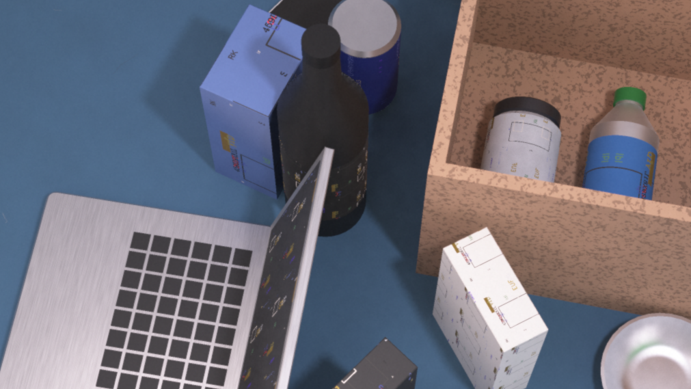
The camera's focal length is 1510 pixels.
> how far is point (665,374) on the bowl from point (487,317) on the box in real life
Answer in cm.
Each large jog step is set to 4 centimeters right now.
23.5 centimeters
